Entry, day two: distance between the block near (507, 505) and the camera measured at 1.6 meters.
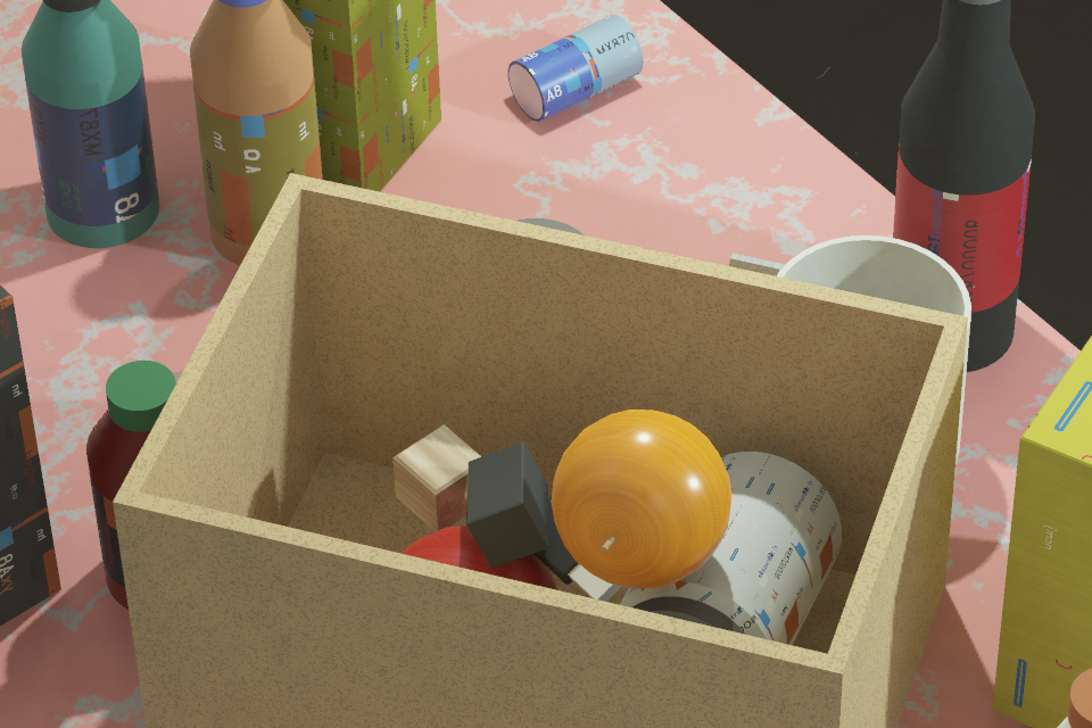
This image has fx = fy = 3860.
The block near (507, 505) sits 1.6 meters from the camera.
